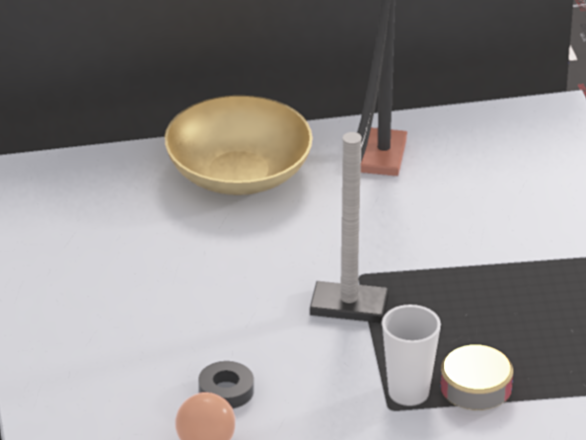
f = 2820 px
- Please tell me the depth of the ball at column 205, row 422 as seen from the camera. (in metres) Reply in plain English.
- Seen from the camera, the ball at column 205, row 422 lies at a depth of 3.23 m.
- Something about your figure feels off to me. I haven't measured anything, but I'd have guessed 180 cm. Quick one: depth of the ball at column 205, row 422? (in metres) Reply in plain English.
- The distance from the camera to the ball at column 205, row 422 is 3.23 m.
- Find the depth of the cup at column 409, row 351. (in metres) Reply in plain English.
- In camera coordinates, the cup at column 409, row 351 has a depth of 3.28 m.
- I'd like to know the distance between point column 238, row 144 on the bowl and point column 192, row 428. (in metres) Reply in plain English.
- The distance from point column 238, row 144 on the bowl to point column 192, row 428 is 0.61 m.
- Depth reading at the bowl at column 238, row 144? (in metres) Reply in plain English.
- In camera coordinates, the bowl at column 238, row 144 has a depth of 3.75 m.
